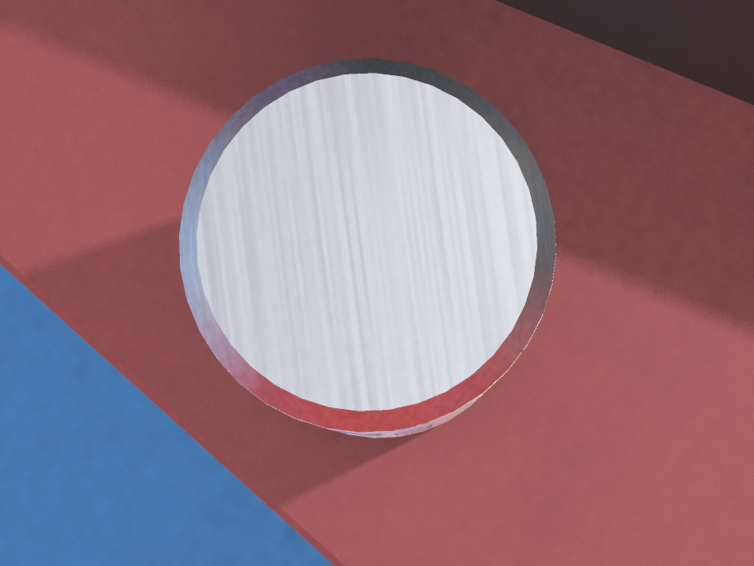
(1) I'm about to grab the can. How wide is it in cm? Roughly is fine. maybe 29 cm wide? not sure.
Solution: 7 cm
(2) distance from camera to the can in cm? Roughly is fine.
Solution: 30 cm
